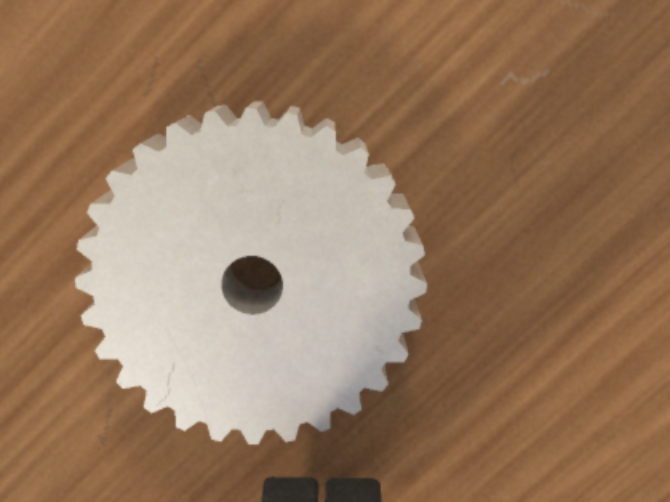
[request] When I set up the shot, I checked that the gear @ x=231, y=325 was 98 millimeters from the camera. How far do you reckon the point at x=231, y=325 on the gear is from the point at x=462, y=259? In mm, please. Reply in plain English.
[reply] I get 31 millimeters.
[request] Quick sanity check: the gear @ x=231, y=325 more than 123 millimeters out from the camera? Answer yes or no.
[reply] No.
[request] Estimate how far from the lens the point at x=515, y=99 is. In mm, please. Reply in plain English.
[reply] Depth: 102 millimeters.
